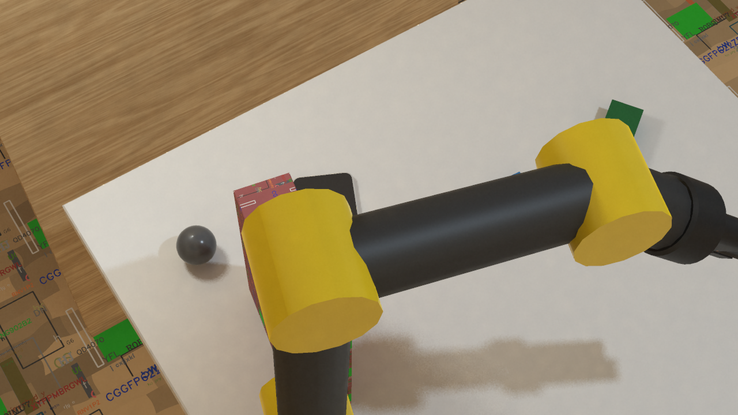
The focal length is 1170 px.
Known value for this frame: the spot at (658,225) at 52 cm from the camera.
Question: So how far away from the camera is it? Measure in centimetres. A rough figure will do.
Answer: 52 cm

